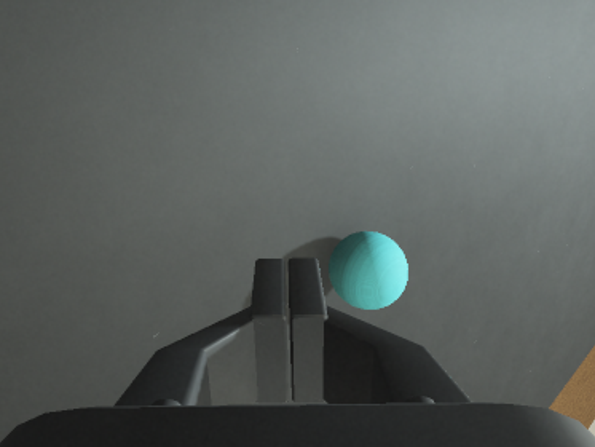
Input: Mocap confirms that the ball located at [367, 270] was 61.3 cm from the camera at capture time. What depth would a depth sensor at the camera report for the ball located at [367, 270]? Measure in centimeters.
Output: 61.3 cm
